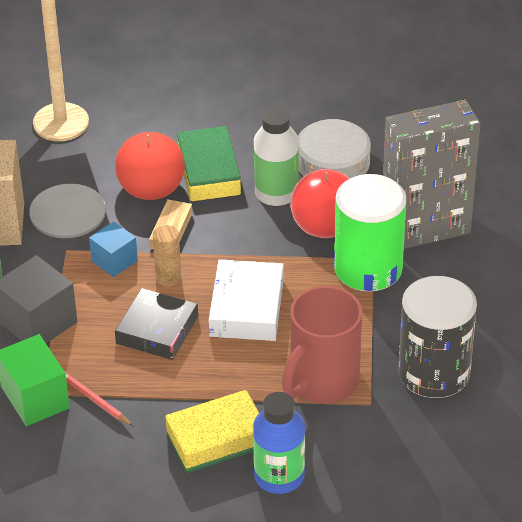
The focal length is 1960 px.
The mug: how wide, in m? 0.07
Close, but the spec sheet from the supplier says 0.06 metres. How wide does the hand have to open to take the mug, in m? 0.06
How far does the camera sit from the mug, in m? 1.65
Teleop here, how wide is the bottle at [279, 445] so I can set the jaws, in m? 0.04
